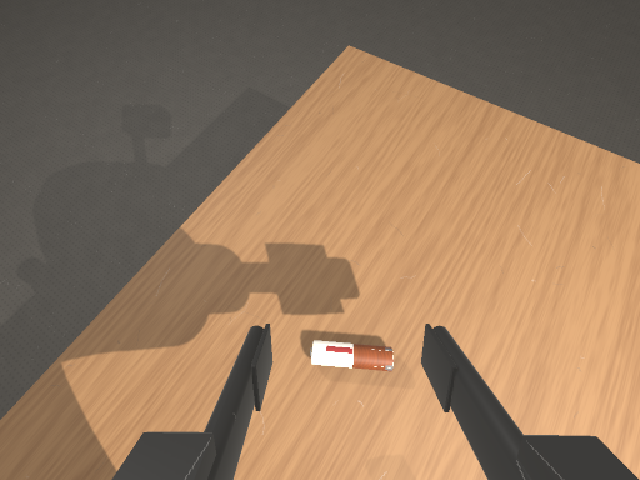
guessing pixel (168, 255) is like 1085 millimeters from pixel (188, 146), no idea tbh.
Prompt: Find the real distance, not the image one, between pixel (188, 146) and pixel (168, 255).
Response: 1048 millimeters

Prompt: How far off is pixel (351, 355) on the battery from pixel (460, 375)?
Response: 78 millimeters

